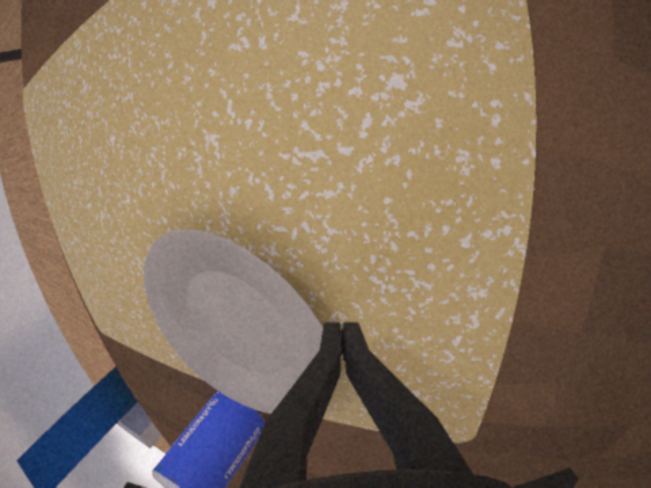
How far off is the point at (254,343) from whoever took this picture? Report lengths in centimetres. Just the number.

24

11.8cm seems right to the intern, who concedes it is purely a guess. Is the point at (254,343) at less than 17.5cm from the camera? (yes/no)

No.

